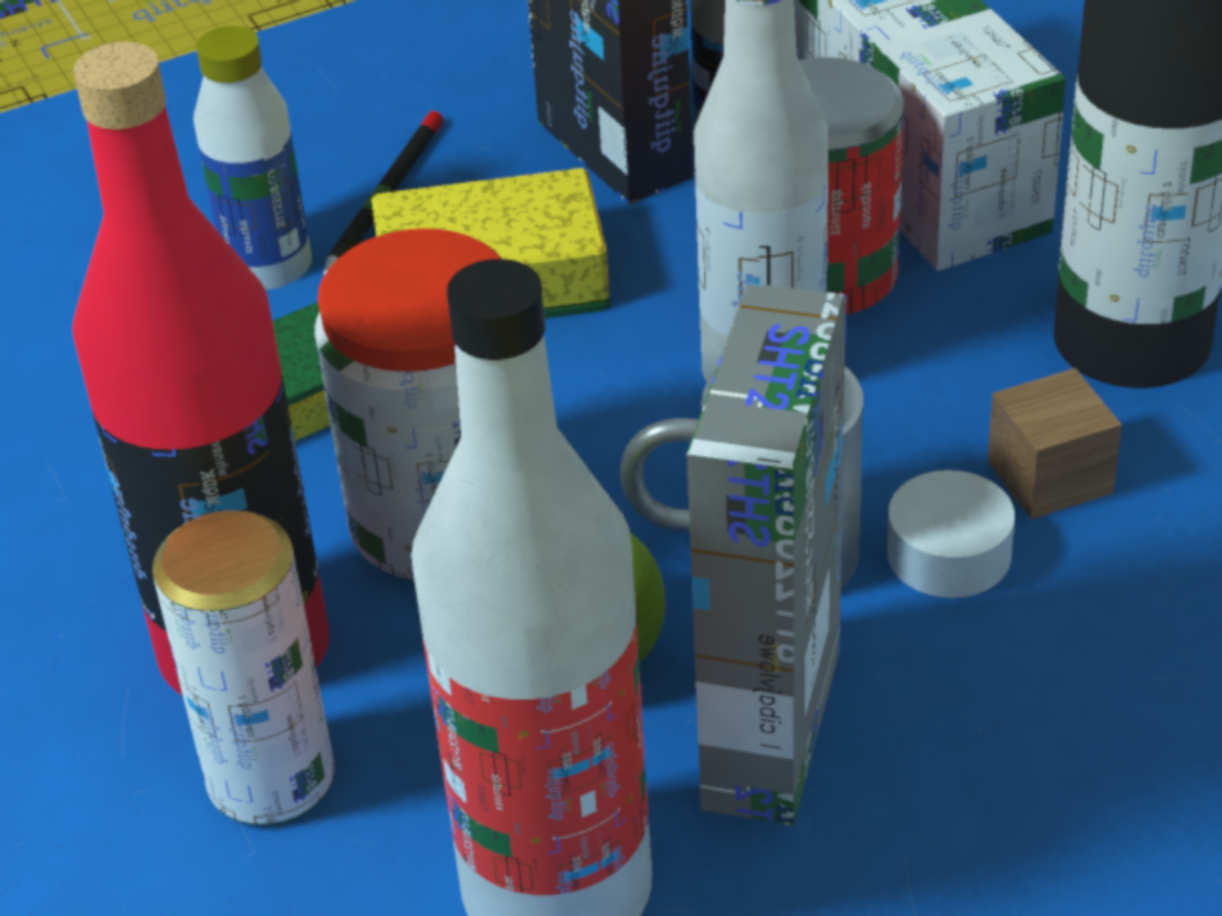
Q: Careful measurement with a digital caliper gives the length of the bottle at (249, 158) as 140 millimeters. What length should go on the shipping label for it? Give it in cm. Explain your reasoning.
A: True span = 14.0 cm (given)
No estimate is needed, so the answer is 14.0 cm.
